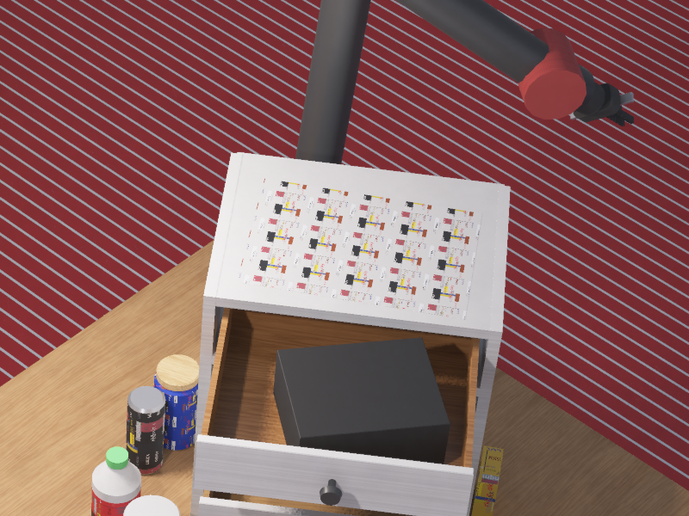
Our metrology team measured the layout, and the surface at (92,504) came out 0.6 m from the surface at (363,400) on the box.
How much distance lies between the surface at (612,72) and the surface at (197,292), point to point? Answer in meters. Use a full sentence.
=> The distance from the surface at (612,72) to the surface at (197,292) is 2.69 m.
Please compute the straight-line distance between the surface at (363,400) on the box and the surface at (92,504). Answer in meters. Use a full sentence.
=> The straight-line distance between the surface at (363,400) on the box and the surface at (92,504) is 0.6 m.
